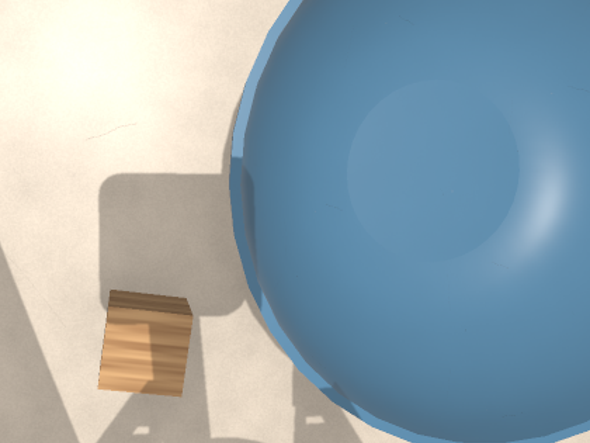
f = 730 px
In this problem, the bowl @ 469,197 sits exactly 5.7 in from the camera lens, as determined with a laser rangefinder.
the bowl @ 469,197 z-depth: 5.7 in
